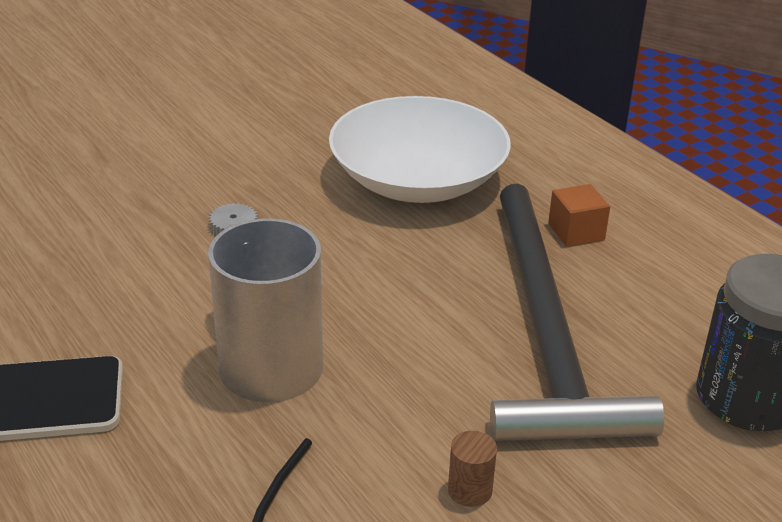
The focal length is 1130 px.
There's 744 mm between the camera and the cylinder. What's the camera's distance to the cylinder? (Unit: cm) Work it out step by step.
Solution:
Distance ≈ 74.4 cm (given)
So the depth is 74.4 cm.
